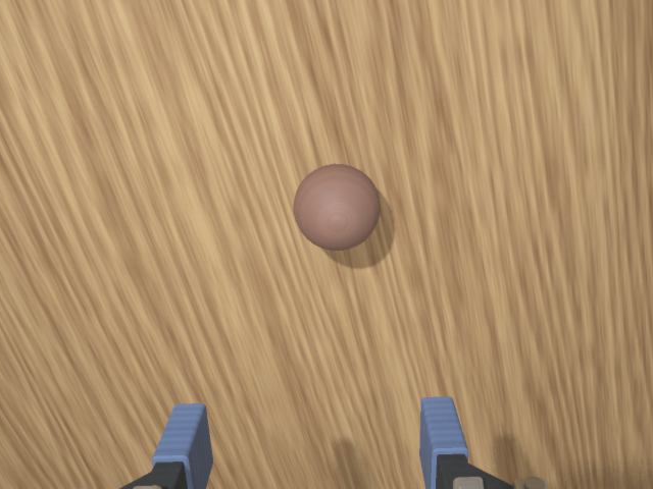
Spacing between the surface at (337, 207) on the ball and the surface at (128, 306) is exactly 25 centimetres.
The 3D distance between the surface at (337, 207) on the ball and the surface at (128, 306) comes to 25 centimetres.
